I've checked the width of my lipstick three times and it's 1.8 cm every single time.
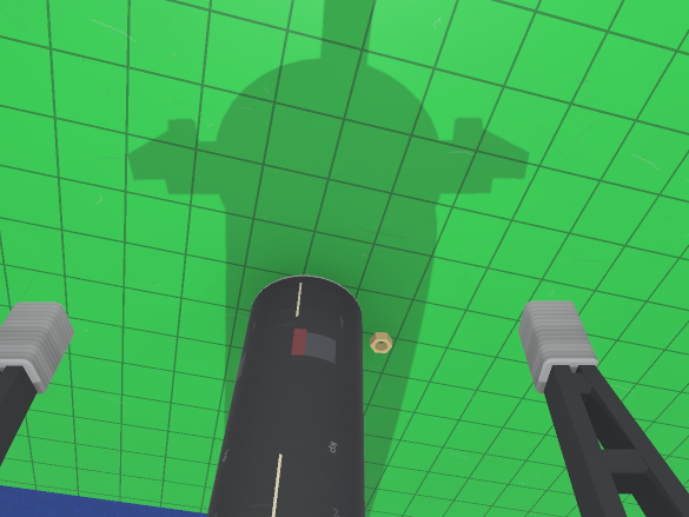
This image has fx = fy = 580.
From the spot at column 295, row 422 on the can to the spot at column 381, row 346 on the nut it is 10 cm.
